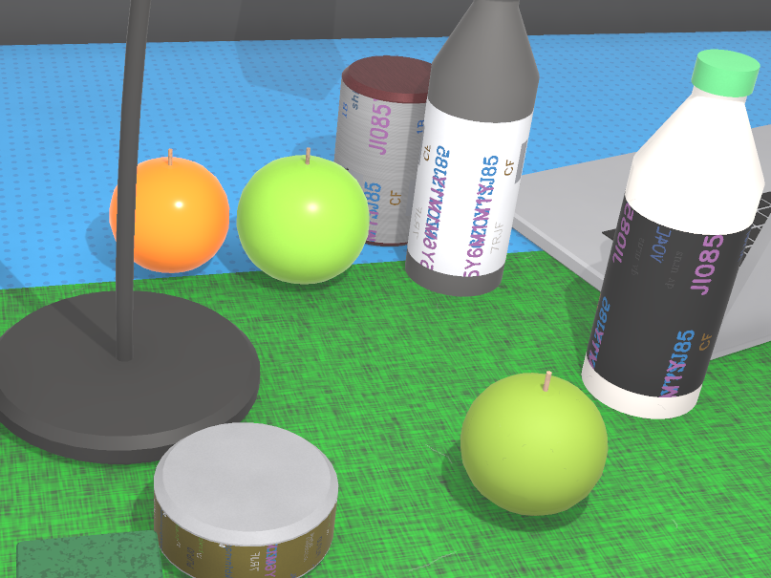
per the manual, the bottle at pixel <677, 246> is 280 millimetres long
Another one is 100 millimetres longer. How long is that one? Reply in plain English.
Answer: That would be 380 millimetres.
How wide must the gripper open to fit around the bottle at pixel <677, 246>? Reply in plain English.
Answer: 91 millimetres wide.
